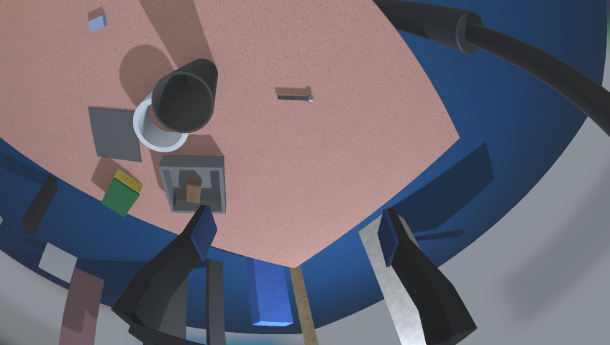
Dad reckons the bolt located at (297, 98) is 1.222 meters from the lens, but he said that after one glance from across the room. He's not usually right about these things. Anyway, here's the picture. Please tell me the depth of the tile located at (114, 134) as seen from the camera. 0.317 meters
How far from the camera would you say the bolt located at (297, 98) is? 0.355 meters
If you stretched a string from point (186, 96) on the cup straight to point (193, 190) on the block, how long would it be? 0.197 meters
